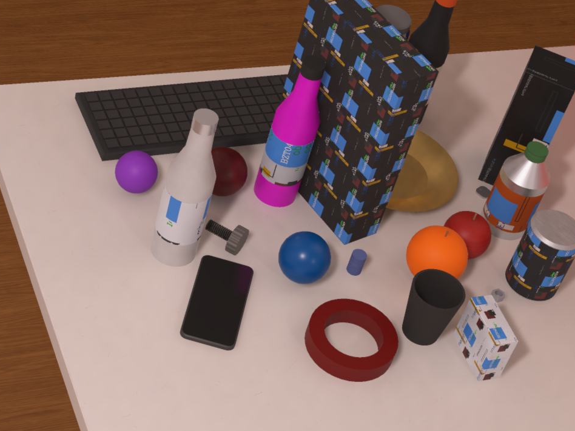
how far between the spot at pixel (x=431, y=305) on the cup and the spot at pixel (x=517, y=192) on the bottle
0.3 m.
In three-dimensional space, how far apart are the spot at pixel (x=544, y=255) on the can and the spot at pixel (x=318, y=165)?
0.3 m.
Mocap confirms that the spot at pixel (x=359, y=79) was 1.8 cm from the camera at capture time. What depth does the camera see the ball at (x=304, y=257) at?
1.8 m.
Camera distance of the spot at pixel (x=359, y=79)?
1.8 cm can't be right. It looks like about 1.8 m.
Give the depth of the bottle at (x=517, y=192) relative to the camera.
1.9 m.
